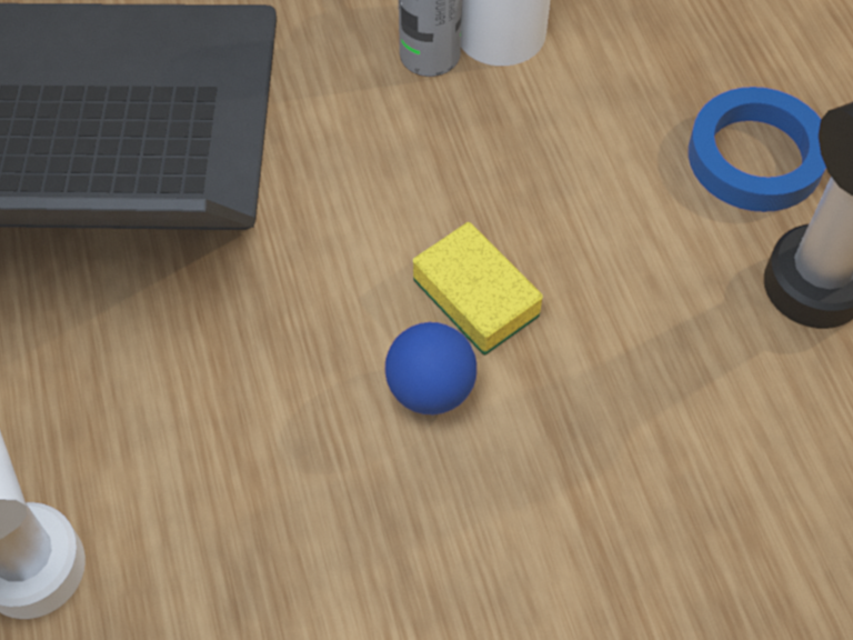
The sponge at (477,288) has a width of 62mm.
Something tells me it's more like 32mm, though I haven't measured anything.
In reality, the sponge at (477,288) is 62mm wide.
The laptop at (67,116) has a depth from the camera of 1068mm.
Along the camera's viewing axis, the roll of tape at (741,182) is 1004mm out.
